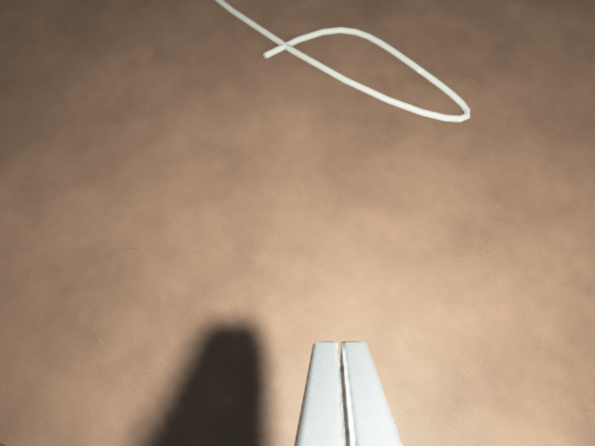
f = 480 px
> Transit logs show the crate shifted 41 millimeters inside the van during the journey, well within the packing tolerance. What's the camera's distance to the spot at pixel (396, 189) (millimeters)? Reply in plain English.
304 millimeters, roughly.
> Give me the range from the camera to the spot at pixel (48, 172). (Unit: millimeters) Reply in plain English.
The camera is 310 millimeters from the spot at pixel (48, 172).
